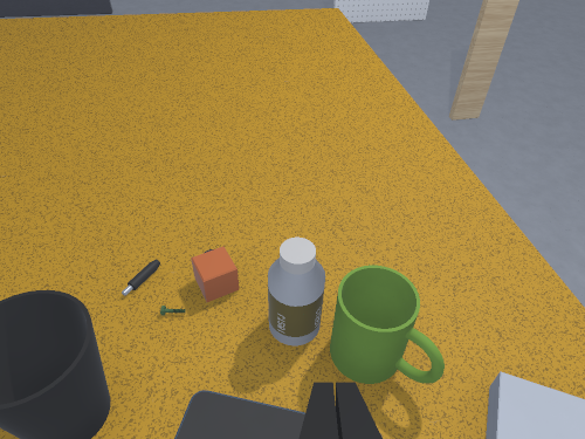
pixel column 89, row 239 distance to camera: 51.6 cm
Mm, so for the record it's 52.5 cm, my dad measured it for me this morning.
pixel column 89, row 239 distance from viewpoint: 52.5 cm
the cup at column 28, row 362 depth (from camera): 36.4 cm
